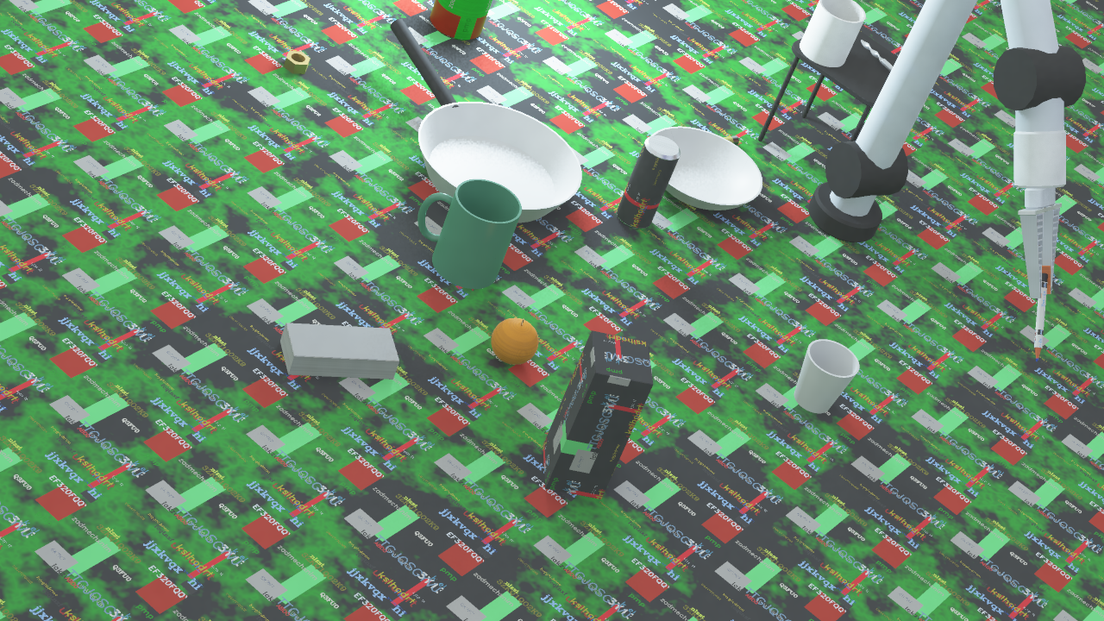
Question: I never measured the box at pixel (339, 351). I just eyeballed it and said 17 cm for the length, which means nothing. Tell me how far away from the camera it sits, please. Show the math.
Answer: Real span ≈ 14.4 cm
Edge pixels: (282, 348), (397, 353)
Span in pixels = √((397 − 282)² + (353 − 348)²) = 115 px
Focal length ≈ 2260 px
Depth = focal length × real span ÷ span in pixels = 2260 × 14.4 ÷ 115 = 283.0 cm
